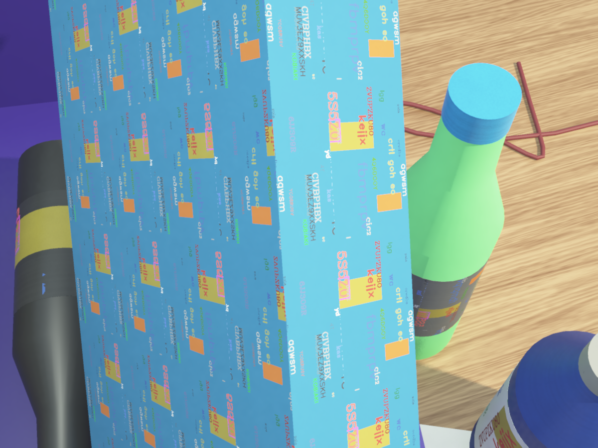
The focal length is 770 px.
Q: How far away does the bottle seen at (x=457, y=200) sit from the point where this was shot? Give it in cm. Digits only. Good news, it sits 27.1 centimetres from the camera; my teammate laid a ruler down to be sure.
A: 27.1
